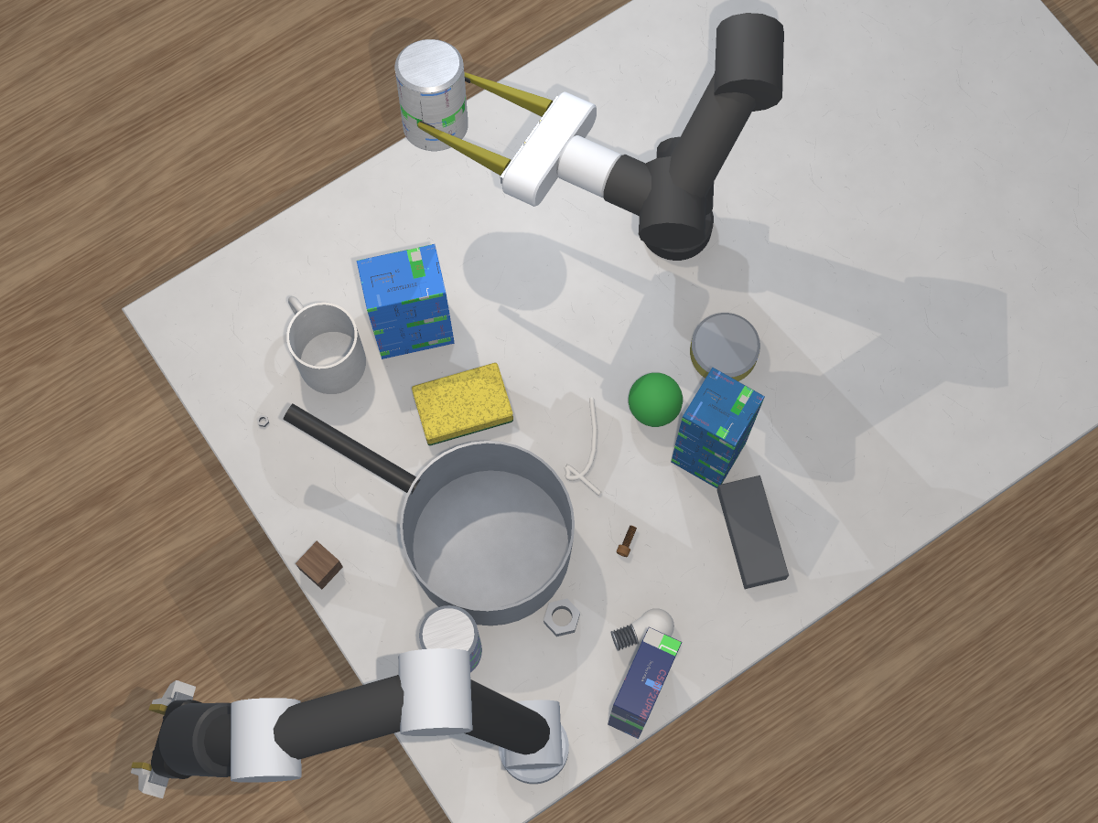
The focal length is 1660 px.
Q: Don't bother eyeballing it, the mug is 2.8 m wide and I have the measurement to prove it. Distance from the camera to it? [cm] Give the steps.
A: 2.8 m can't be right, so I'll go by the picture.
True size ≈ 8.6 cm
Opposite edges: (291, 352), (357, 330)
Size in pixels = √((357 - 291)² + (352 - 330)²) = 70 px
Depth = focal length × true size / size in pixels = 1660 × 8.6 / 70 = 203.9 cm
